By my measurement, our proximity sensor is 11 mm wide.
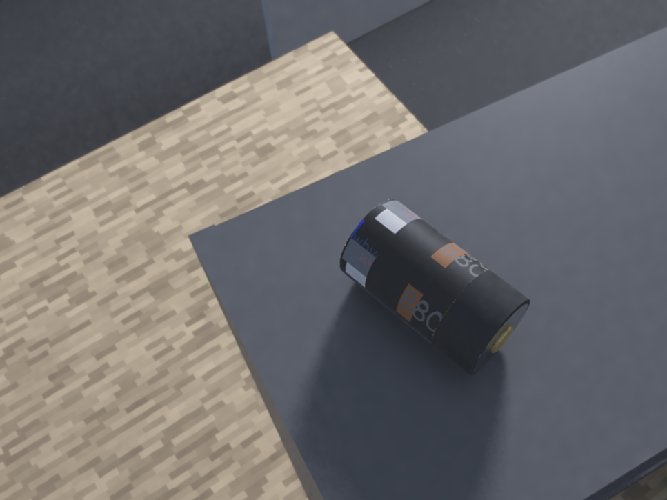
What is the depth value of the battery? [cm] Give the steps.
Actual span: about 3.2 cm
Opposite edges: (402, 321), (458, 247)
Apparent span = sqrt((458 - 402)^2 + (321 - 247)^2) = 93 px
Focal length: about 700 px
Depth = focal length * actual span / apparent span = 700 * 3.2 / 93 = 24.1 cm
